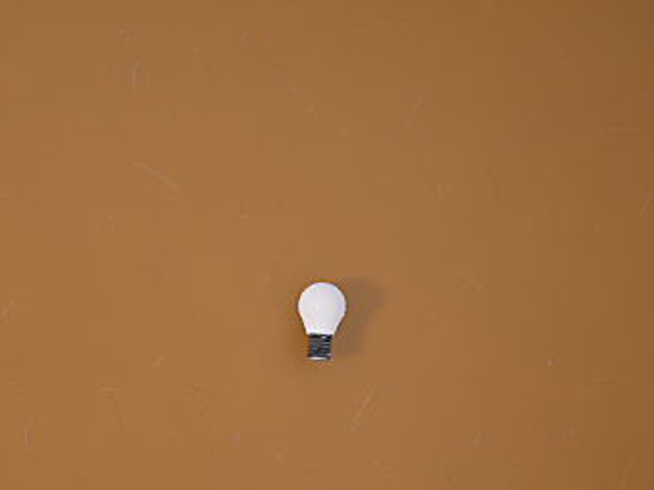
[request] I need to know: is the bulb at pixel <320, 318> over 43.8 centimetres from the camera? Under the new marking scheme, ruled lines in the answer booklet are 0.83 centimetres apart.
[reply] no
